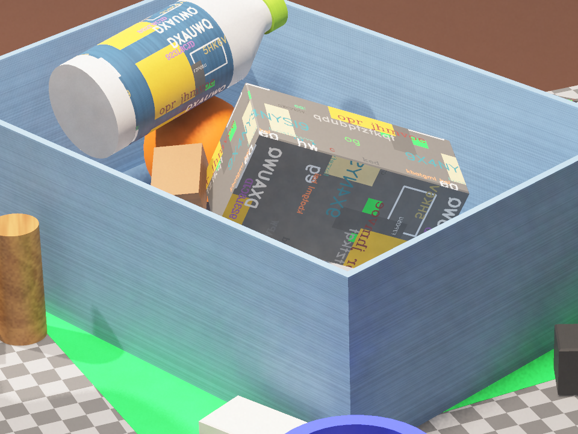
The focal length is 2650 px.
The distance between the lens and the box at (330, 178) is 1.59 meters.
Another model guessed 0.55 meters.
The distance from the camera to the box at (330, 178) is 1.59 meters.
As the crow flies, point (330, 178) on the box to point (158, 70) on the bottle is 0.15 meters.
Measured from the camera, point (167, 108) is 1.67 meters away.
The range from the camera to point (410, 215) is 1.62 meters.
